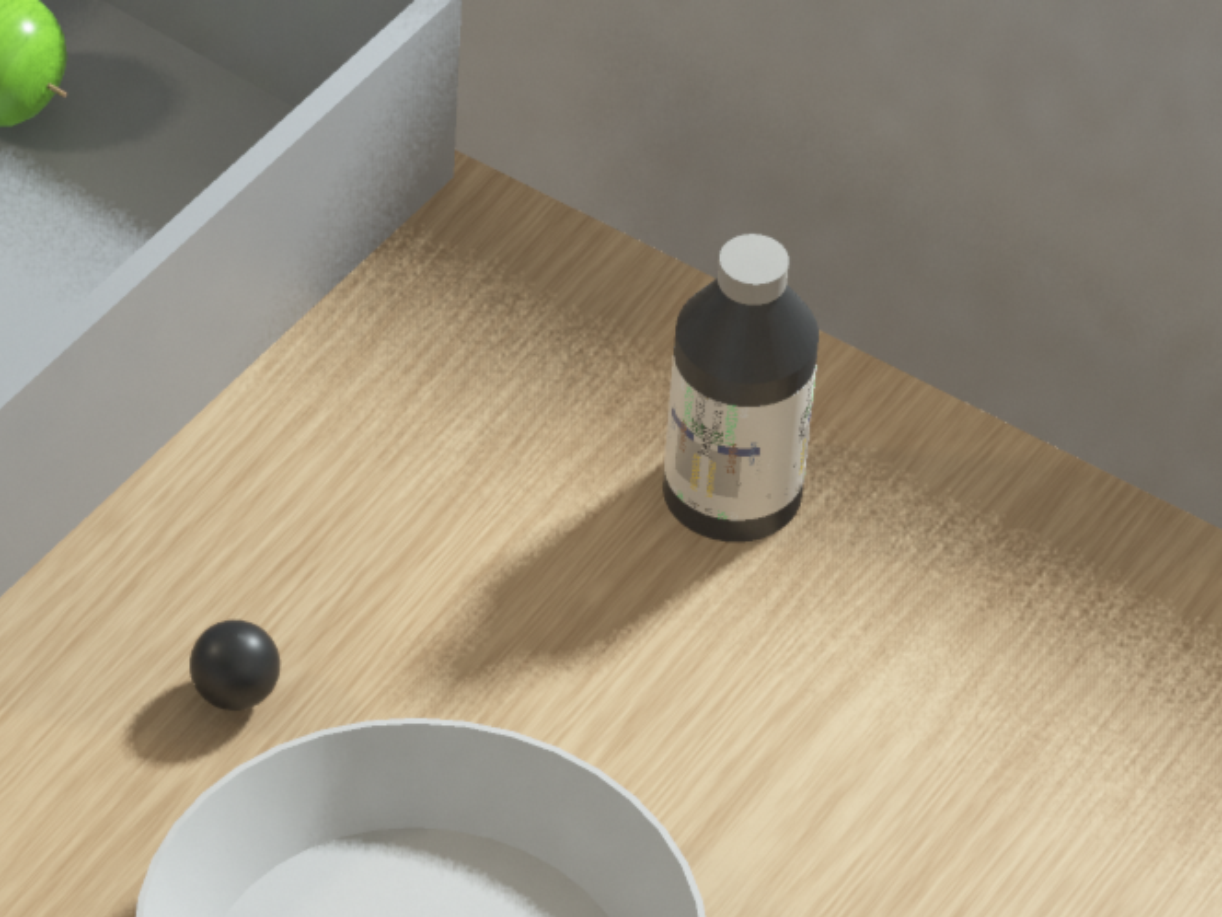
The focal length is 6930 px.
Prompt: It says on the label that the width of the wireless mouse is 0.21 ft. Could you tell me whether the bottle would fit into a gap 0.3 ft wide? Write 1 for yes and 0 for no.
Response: 1

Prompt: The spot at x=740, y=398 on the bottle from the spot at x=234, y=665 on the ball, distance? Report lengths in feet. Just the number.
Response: 0.8

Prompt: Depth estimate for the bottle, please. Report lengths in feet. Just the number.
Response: 9.9

